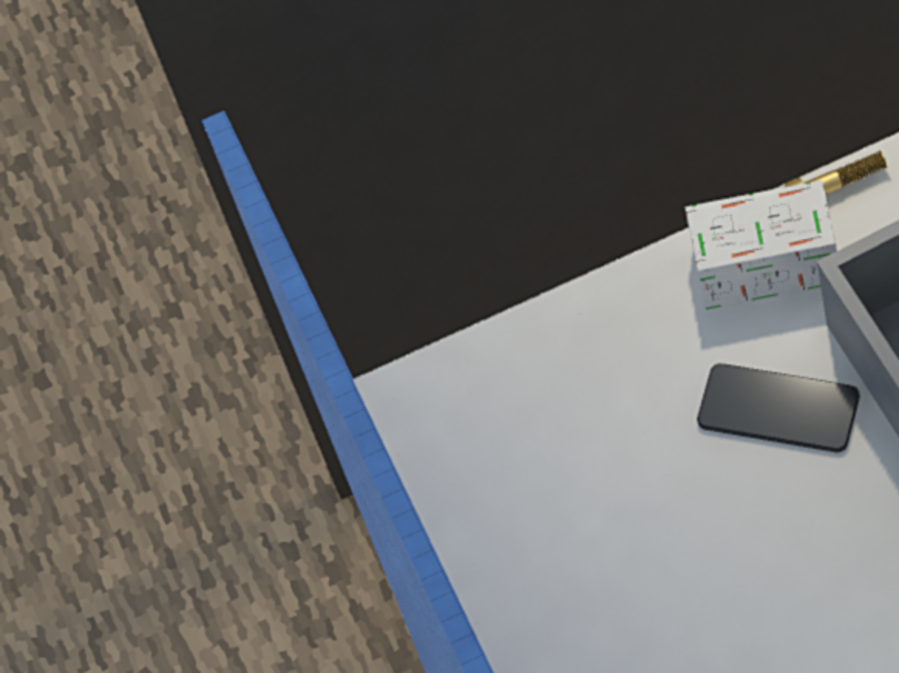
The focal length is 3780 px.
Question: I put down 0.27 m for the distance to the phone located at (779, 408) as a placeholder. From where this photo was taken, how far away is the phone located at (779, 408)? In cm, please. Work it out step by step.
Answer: Real size ≈ 14.3 cm
Edges: (704, 395), (853, 420)
Apparent size = √((853 - 704)² + (420 - 395)²) = 151 px
Distance from the camera = focal length · real size / apparent size = 3780 · 14.3 / 151 = 358.0 cm
